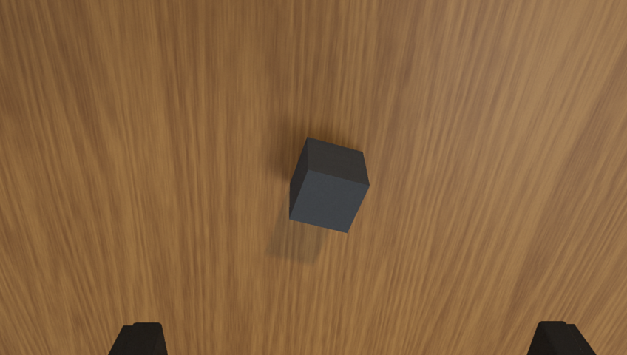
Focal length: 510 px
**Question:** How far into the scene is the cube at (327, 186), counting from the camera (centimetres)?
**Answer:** 17.2 centimetres

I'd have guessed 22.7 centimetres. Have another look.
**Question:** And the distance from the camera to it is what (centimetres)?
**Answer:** 17.2 centimetres

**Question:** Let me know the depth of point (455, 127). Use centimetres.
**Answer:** 18.6 centimetres

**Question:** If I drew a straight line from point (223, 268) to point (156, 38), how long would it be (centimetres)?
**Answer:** 10.4 centimetres

